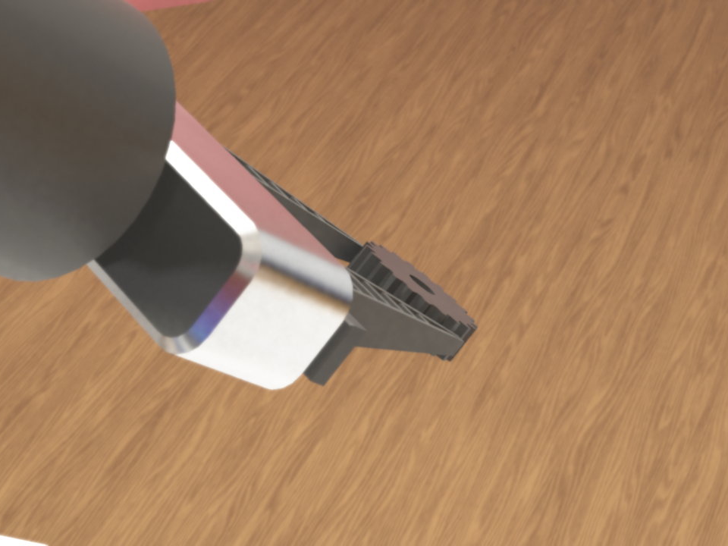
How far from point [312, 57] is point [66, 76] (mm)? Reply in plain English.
3061 mm or so.
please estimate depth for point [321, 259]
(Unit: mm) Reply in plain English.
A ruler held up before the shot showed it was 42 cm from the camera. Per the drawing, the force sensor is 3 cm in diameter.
That's 420 mm.
